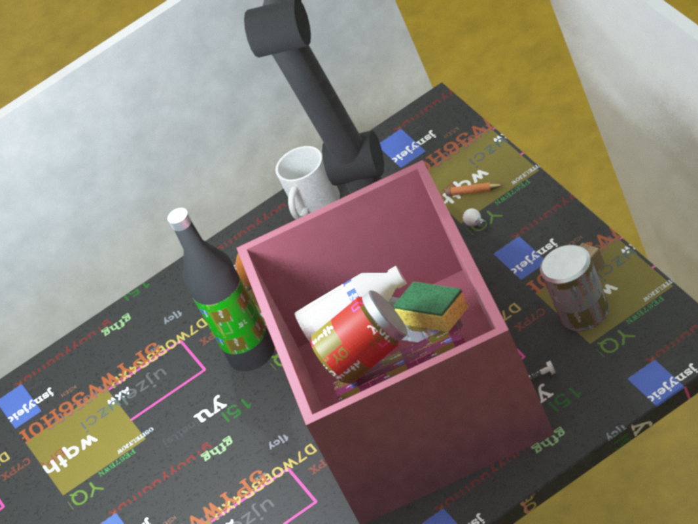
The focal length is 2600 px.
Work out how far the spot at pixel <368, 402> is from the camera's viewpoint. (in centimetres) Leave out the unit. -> 349
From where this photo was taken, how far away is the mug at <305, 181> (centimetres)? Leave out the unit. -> 406
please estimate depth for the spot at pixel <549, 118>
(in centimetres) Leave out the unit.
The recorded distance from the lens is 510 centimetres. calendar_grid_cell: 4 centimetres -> 510
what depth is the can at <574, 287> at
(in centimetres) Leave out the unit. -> 351
